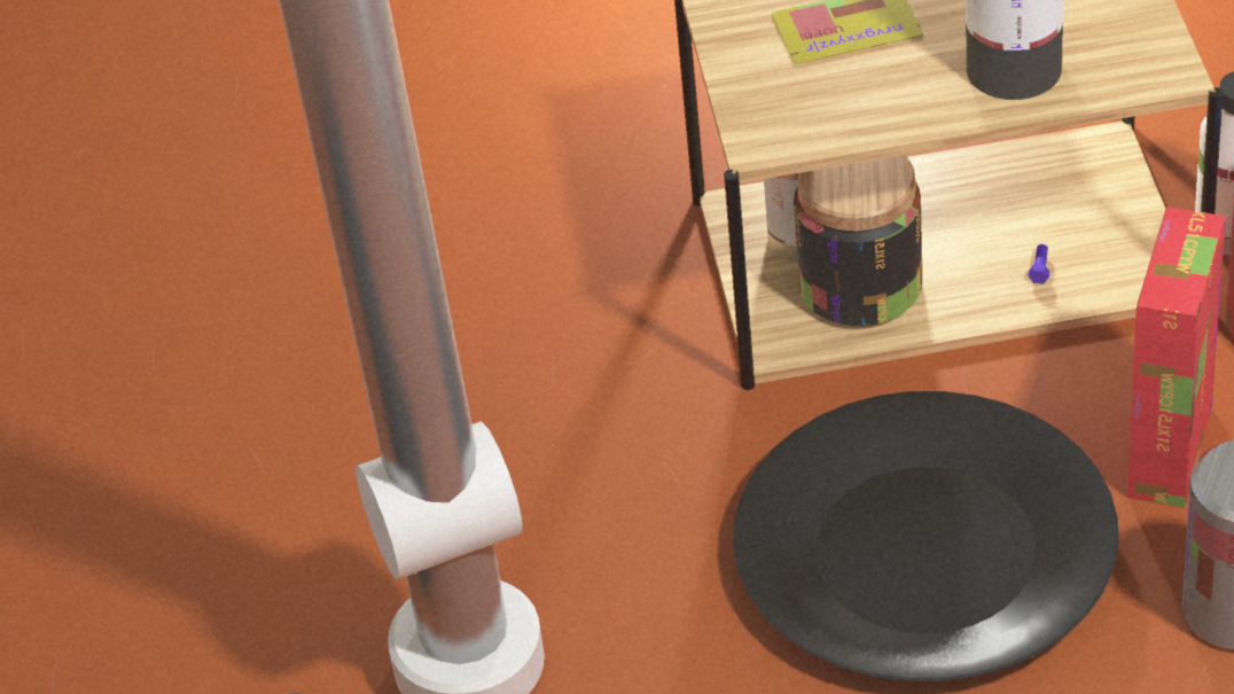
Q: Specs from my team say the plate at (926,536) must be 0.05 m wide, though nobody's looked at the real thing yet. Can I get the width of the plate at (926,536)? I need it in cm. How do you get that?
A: Depth ≈ 195.1 cm
Endpoints: (733, 536), (1118, 536)
Span in pixels = 1118 - 733 = 385 px
Focal length ≈ 3180 px
Physical span = depth * span in pixels / focal length = 195.1 * 385 / 3180 = 23.6 cm
